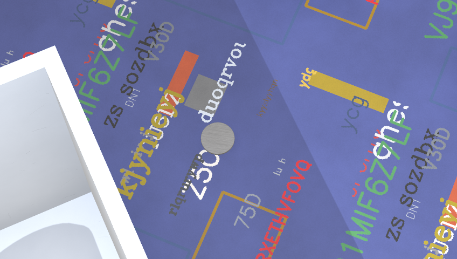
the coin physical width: 2.3cm
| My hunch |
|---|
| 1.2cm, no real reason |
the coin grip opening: 2.3cm
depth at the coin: 83.9cm
